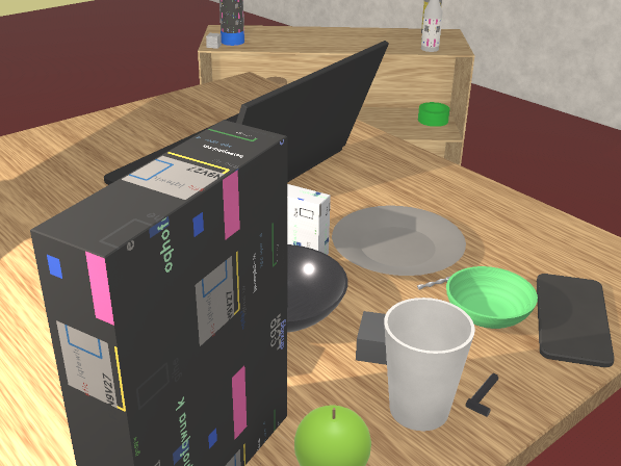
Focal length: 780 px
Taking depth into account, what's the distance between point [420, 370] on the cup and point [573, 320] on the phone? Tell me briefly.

That's roughly 262 mm.

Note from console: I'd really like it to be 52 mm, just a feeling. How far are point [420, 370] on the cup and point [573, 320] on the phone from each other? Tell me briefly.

Approximately 262 mm.

